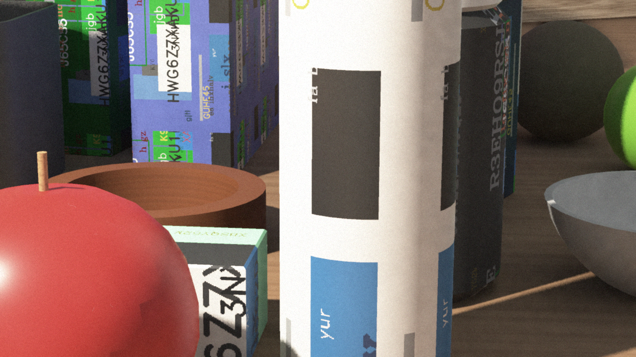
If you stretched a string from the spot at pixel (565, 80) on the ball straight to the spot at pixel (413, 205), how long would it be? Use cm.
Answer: 37.3
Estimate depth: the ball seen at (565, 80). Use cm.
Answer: 69.3
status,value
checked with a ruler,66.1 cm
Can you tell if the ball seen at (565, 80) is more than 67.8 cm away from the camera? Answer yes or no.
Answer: No
